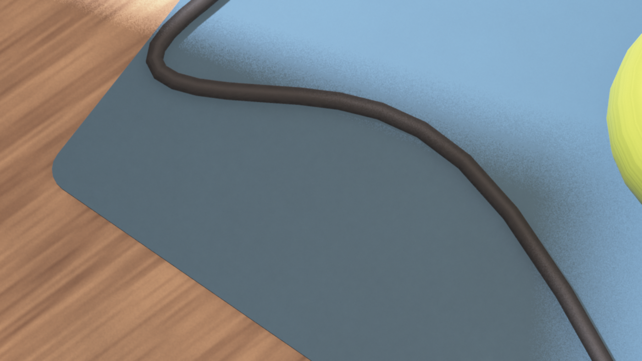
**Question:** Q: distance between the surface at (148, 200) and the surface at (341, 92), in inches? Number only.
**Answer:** 3

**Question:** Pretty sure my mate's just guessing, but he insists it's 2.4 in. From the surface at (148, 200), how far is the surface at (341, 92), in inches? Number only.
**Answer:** 3

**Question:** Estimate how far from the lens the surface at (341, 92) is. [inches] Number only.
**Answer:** 21.9

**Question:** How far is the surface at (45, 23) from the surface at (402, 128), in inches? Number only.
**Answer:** 5.2

